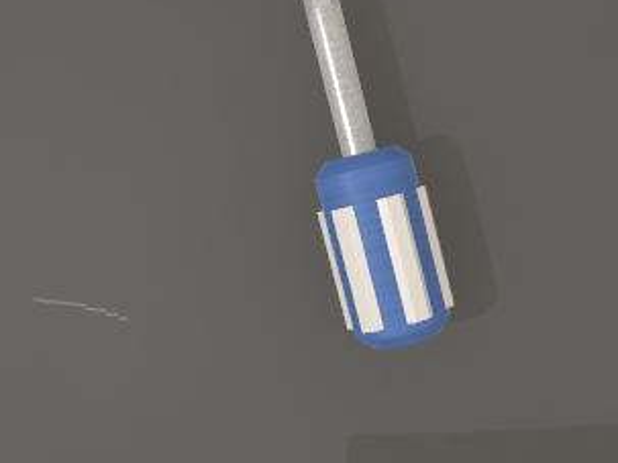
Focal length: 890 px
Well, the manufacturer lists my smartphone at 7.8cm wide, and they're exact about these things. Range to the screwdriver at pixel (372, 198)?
Its depth is about 18.1cm.

